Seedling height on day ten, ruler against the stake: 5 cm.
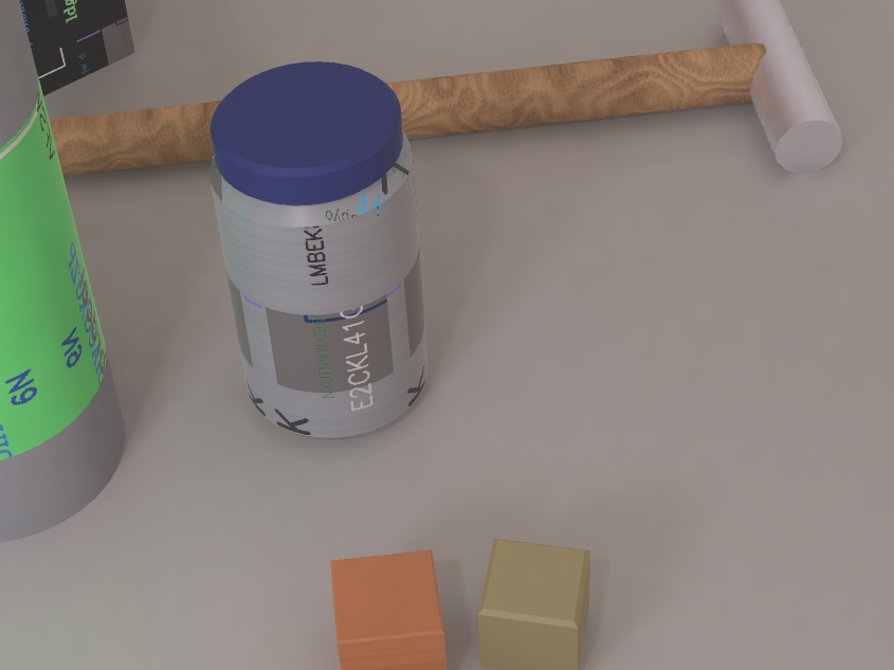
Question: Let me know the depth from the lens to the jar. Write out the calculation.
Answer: Real span ≈ 6.5 cm
Edge pixels: (224, 262), (418, 237)
Span in pixels = √((418 − 224)² + (262 − 237)²) = 196 px
Focal length ≈ 1680 px
Depth = focal length × real span ÷ span in pixels = 1680 × 6.5 ÷ 196 = 55.7 cm
